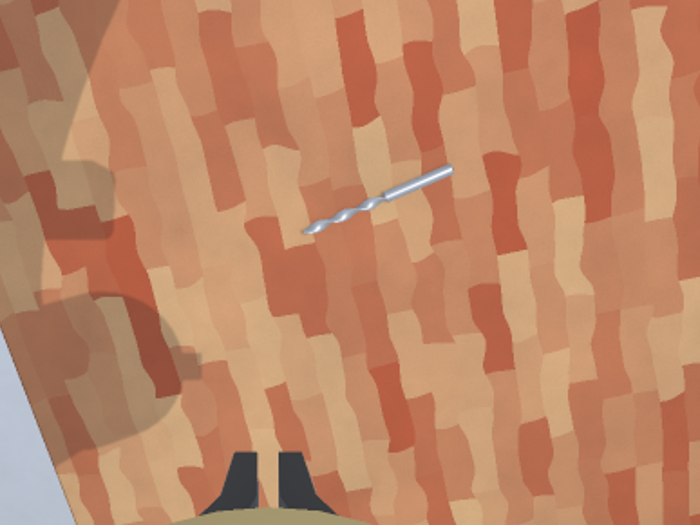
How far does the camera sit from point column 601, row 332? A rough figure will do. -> About 37 centimetres.
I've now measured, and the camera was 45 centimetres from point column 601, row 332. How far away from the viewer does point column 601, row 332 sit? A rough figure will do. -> That's 45 centimetres.
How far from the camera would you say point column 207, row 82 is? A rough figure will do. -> 39 centimetres from the camera.
